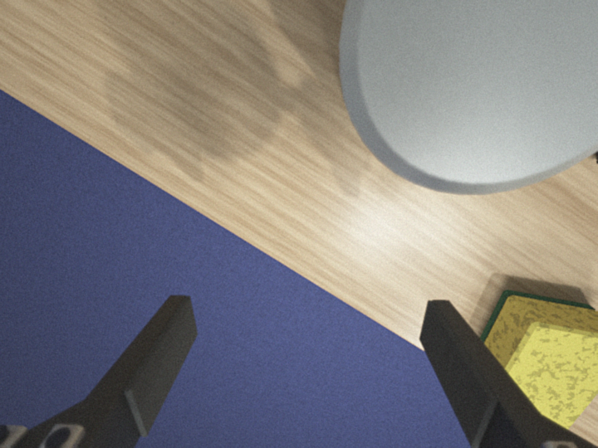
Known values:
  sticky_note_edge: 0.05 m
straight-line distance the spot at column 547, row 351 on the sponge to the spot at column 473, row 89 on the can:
0.2 m
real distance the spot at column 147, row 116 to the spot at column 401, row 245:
0.21 m
